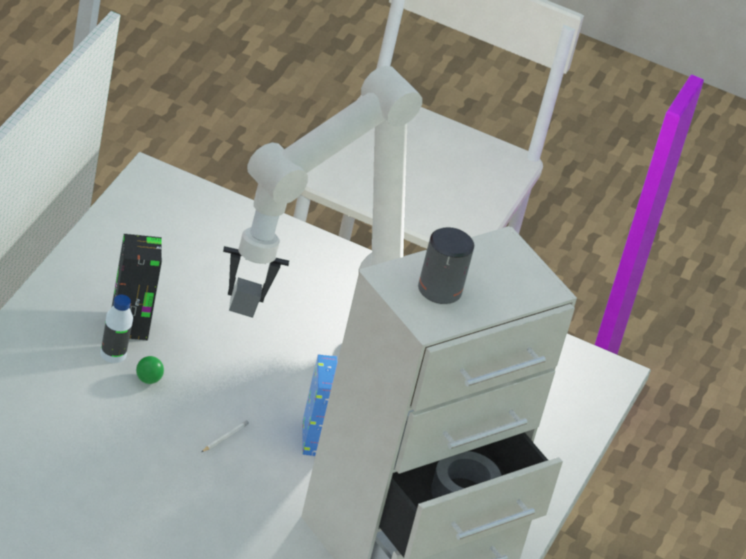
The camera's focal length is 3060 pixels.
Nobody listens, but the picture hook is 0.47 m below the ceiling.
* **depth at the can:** 4.95 m
